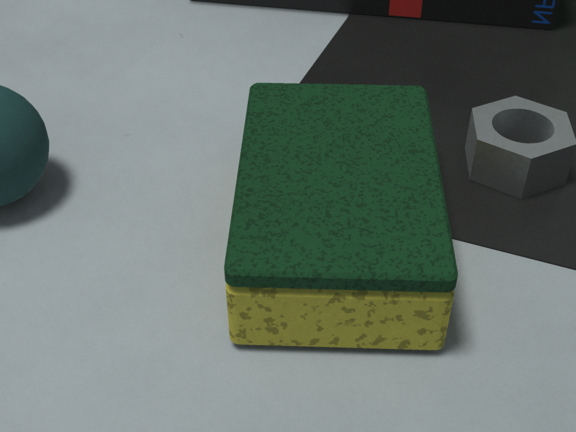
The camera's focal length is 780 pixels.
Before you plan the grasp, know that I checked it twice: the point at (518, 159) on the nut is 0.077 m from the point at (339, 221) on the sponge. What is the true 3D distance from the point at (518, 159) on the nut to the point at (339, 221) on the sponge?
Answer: 0.077 m
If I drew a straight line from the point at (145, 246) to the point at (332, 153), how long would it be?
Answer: 0.066 m
